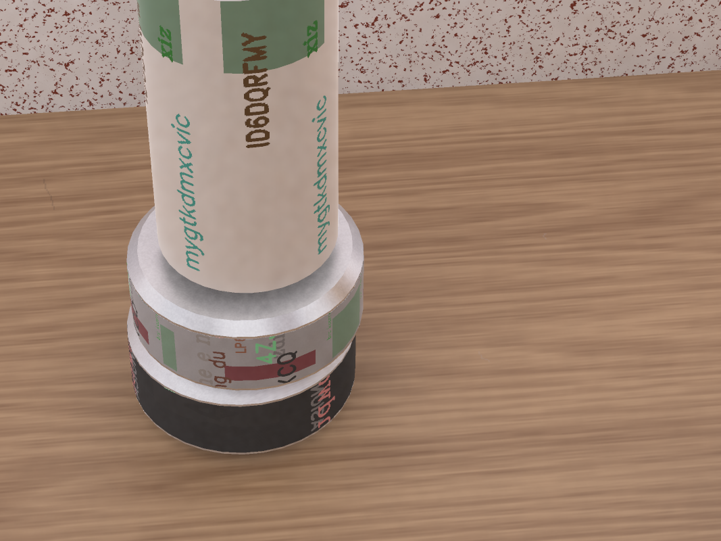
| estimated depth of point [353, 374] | 71.1 centimetres |
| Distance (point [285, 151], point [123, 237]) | 18.7 centimetres |
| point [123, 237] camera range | 77.9 centimetres |
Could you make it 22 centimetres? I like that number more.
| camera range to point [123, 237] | 77.9 centimetres |
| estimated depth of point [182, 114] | 60 centimetres |
